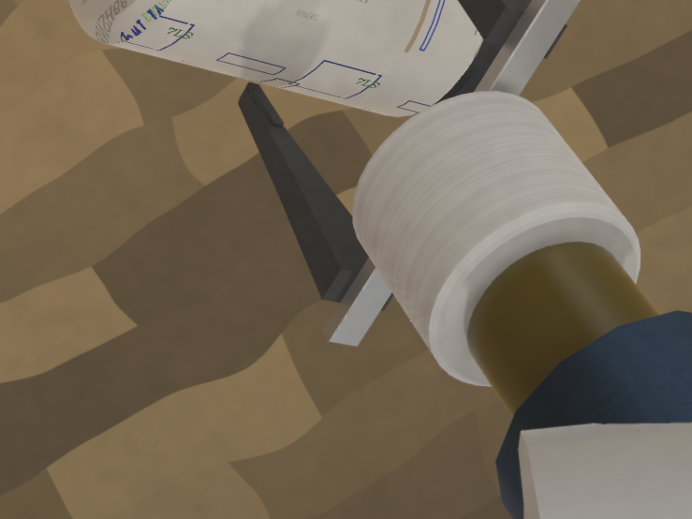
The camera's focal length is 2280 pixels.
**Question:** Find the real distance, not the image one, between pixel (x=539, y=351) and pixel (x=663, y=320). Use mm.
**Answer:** 38mm

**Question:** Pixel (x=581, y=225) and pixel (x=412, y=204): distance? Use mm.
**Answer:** 48mm

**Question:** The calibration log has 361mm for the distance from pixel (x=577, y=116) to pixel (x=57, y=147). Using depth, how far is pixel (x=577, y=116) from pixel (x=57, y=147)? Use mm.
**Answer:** 361mm

